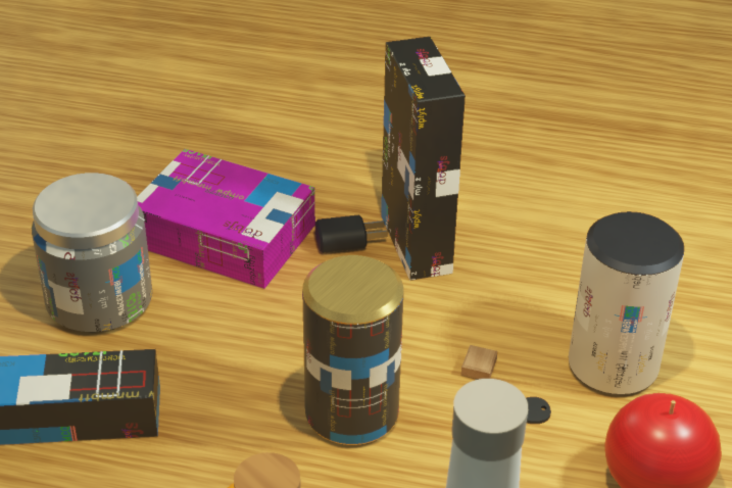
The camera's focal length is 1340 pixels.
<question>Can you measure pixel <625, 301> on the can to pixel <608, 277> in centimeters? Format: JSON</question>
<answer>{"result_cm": 2.1}</answer>
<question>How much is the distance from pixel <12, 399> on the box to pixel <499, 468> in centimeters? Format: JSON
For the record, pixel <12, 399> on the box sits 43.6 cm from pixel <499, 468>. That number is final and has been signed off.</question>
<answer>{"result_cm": 43.6}</answer>
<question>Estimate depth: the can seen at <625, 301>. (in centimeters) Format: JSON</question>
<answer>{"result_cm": 86.2}</answer>
